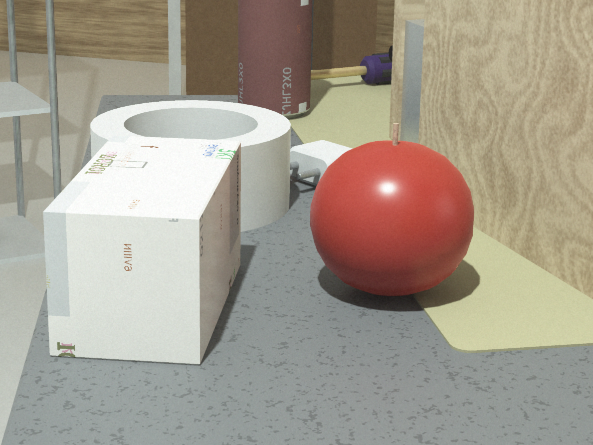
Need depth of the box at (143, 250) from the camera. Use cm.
It's roughly 53.4 centimetres from the lens.
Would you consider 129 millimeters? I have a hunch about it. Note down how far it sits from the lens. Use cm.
That's 53.4 centimetres.
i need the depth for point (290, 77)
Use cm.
Roughly 93 centimetres from the viewpoint.
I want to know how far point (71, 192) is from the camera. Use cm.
About 55.5 centimetres from the camera.
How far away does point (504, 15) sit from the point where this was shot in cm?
Point (504, 15) sits about 67 centimetres away.
